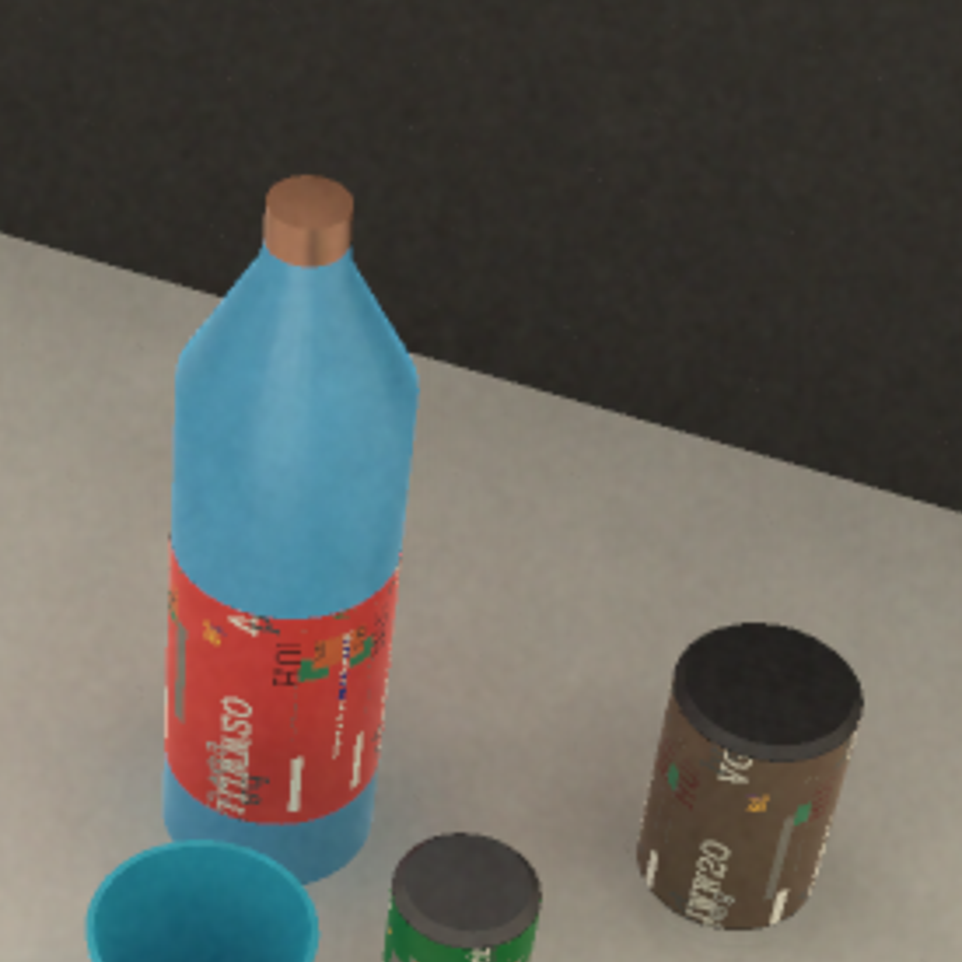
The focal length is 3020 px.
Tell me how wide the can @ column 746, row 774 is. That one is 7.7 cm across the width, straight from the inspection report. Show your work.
True size ≈ 7.7 cm (as stated)
Answer: 7.7 cm
